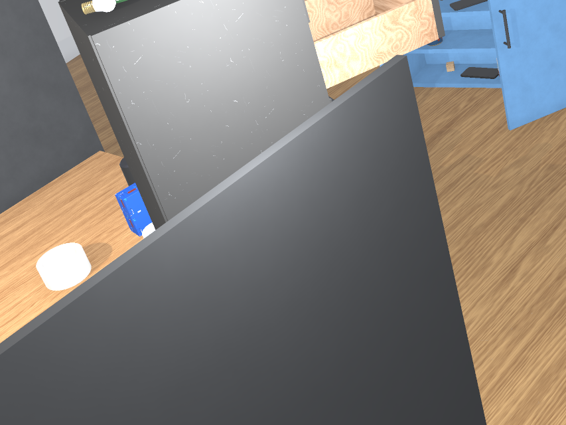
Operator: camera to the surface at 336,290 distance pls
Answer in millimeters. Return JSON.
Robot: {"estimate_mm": 1358}
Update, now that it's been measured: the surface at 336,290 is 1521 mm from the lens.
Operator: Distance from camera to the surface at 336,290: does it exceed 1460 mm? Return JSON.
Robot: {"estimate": true}
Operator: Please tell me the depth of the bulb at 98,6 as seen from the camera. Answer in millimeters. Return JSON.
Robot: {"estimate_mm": 1403}
